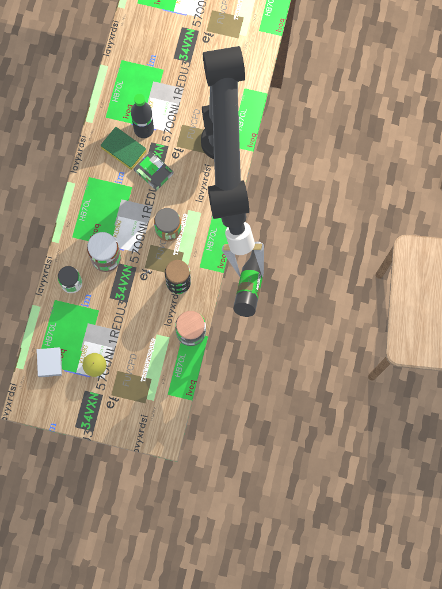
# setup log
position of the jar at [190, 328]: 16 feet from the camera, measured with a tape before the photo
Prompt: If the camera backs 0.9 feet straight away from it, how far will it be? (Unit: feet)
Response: 16.9 feet

